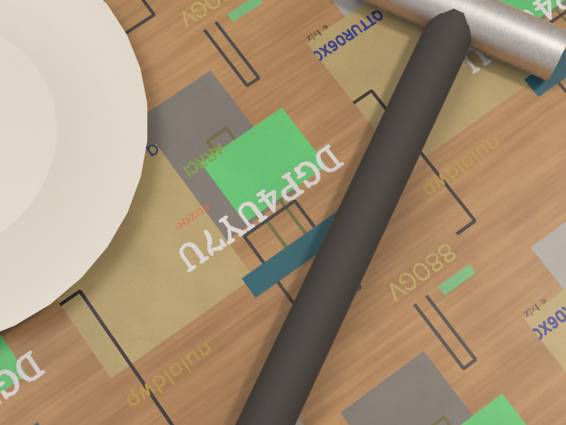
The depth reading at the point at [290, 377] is 501 millimetres.
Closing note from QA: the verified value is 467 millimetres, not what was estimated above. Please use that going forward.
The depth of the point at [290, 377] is 467 millimetres.
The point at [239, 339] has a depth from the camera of 495 millimetres.
